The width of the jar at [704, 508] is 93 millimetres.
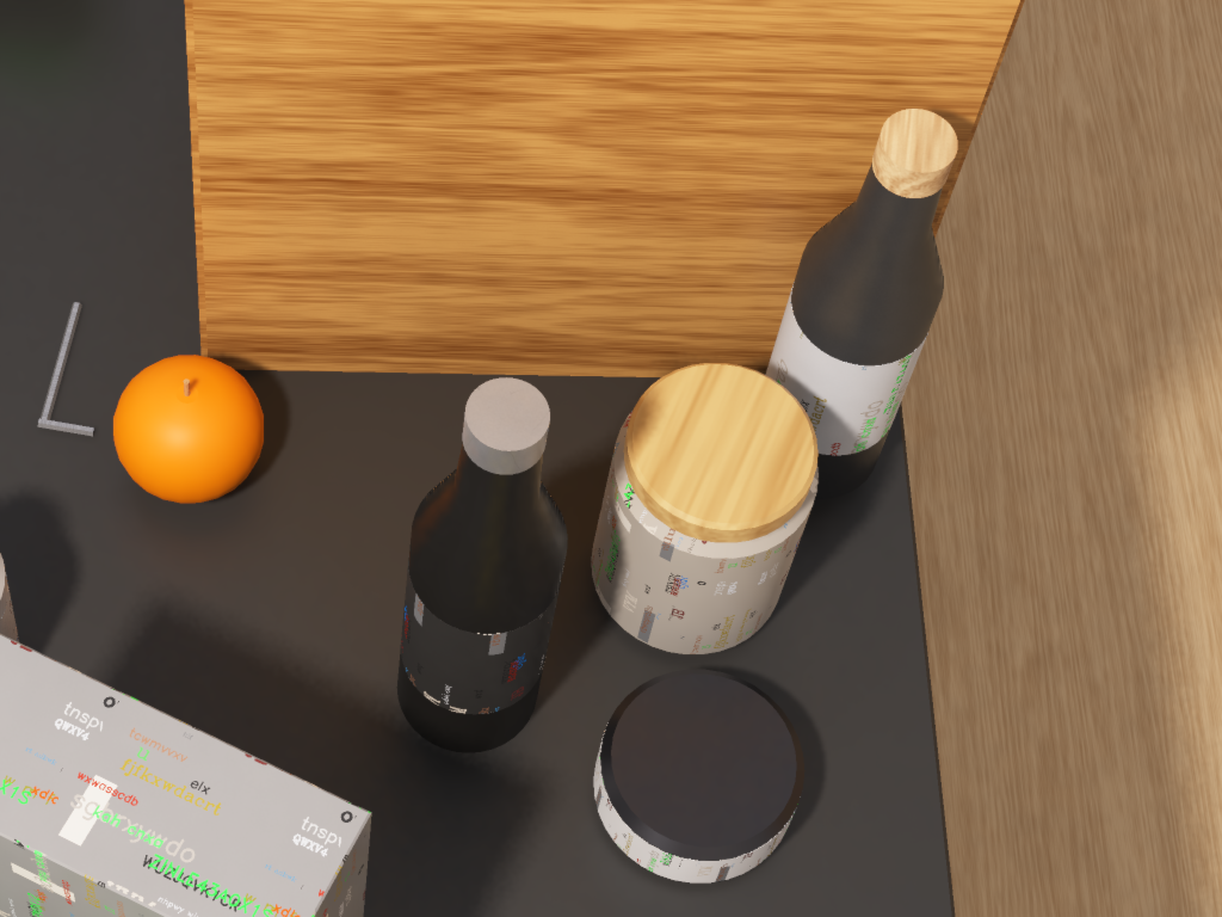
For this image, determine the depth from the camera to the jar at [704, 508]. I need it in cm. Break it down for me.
Real size = 9.3 cm (given)
Edges: (608, 479), (800, 538)
Size in pixels = sqrt((800 - 608)^2 + (538 - 479)^2) = 201 px
Focal length ≈ 2670 px
Distance = focal length * real size / size in pixels = 2670 * 9.3 / 201 = 123.5 cm
